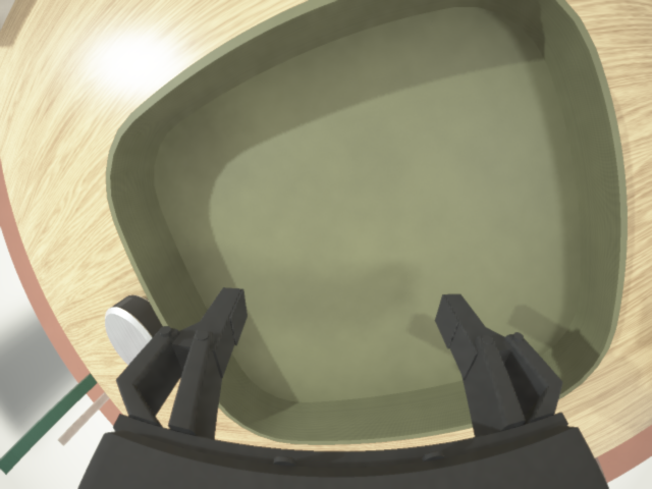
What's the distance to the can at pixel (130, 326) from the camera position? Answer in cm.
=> 20.8
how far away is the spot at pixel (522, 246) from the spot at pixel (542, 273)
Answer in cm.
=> 2.8
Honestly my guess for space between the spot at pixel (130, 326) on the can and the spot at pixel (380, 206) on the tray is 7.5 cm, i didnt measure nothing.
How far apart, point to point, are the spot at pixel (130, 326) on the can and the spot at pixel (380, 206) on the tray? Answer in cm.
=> 23.1
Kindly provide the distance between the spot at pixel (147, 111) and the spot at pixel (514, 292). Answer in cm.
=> 25.3
